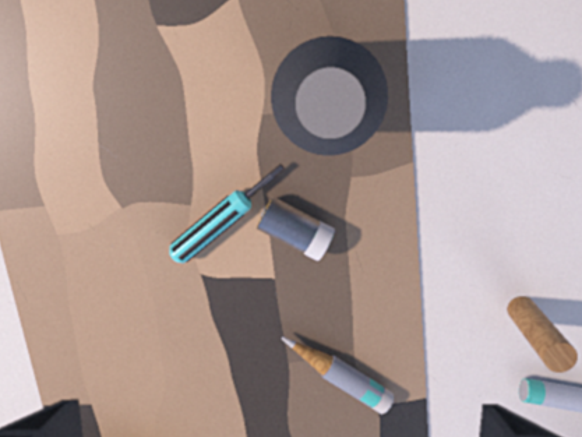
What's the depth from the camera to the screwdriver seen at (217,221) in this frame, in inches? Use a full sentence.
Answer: The camera sees the screwdriver seen at (217,221) at a depth of 15.4 inches.
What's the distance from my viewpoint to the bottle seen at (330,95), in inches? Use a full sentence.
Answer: The scene depth at the bottle seen at (330,95) is 9.3 inches.
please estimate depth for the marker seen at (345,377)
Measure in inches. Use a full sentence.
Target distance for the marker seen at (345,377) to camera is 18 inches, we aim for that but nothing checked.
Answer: Seen from the camera, the marker seen at (345,377) lies at a depth of 16.5 inches.
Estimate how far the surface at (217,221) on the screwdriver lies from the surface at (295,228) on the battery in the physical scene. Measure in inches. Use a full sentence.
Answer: In the real scene, the surface at (295,228) on the battery and the surface at (217,221) on the screwdriver are separated by 2.2 inches, point to point.
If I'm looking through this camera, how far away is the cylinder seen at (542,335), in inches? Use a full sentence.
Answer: The distance between the lens and the cylinder seen at (542,335) is 14.1 inches.
